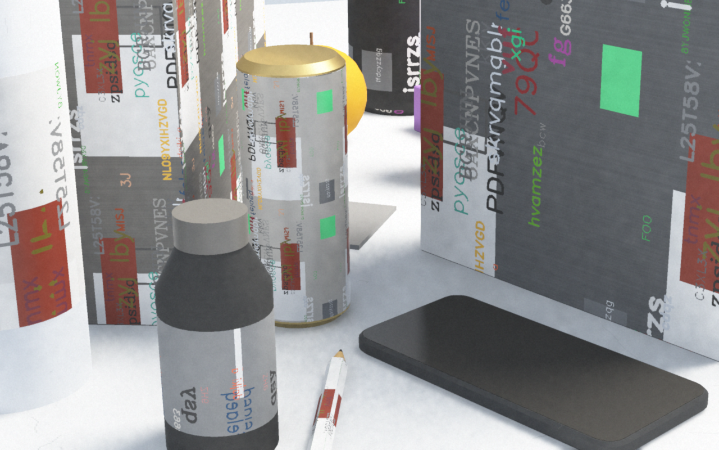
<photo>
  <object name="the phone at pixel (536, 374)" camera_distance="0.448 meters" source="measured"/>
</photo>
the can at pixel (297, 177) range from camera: 0.477 meters.
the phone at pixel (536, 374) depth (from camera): 0.448 meters.
